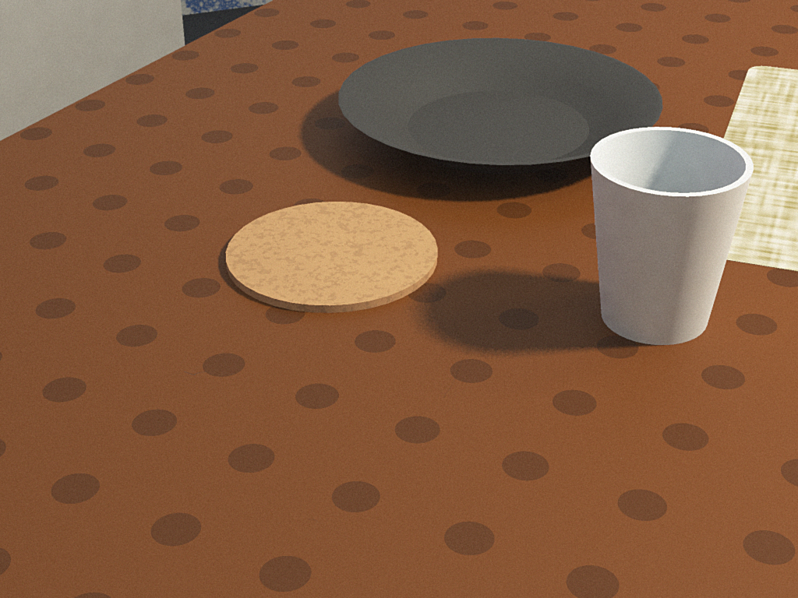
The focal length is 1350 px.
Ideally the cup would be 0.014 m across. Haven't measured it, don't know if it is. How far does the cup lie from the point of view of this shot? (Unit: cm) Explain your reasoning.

Actual size ≈ 5.7 cm
Edges: (596, 235), (733, 235)
Size in the image = 733 − 596 = 137 px
Depth = focal length × actual size ÷ size in the image = 1350 × 5.7 ÷ 137 = 56.2 cm
